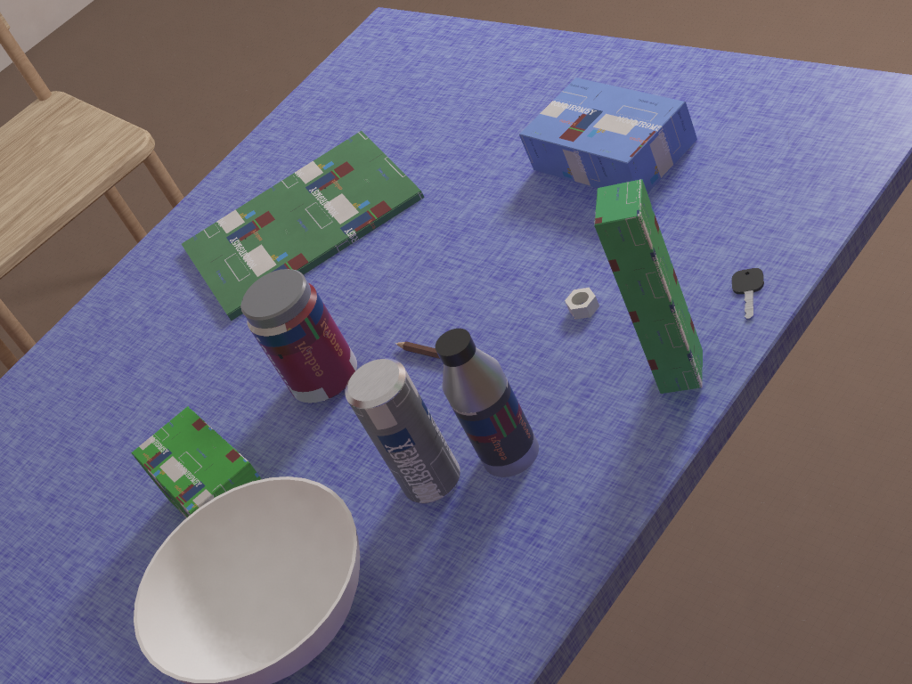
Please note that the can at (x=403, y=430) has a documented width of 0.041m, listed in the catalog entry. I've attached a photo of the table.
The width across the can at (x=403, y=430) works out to 0.041m.
